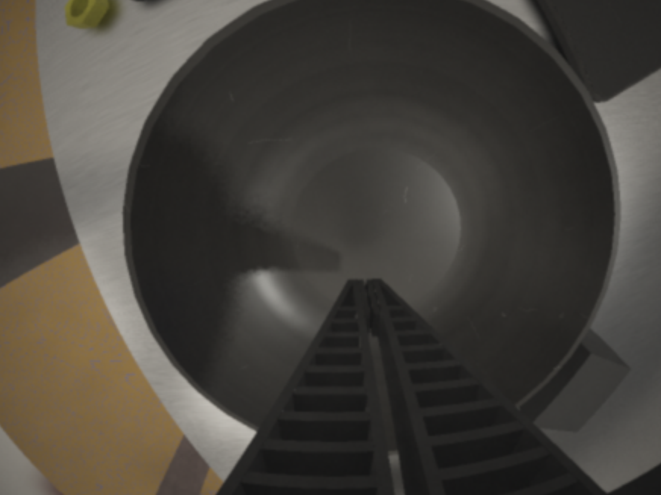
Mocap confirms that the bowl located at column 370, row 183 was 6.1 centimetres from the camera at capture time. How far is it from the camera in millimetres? 61
